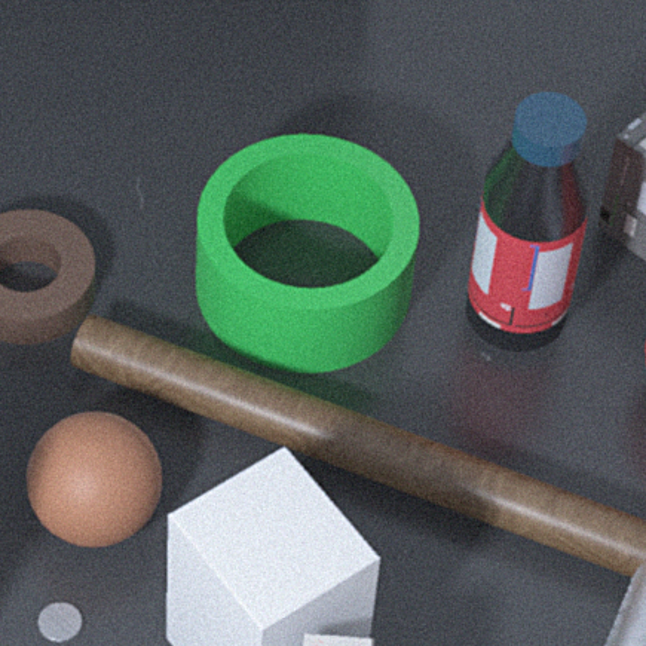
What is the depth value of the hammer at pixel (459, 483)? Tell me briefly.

Maybe 119.7 centimetres.

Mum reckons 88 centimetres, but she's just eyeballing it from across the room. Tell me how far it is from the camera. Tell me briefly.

About 119.7 centimetres.

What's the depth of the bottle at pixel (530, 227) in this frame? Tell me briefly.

About 119.4 centimetres.

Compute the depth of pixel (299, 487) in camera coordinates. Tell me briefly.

Depth: 110.3 centimetres.

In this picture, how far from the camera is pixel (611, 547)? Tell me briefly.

Approximately 118.5 centimetres.

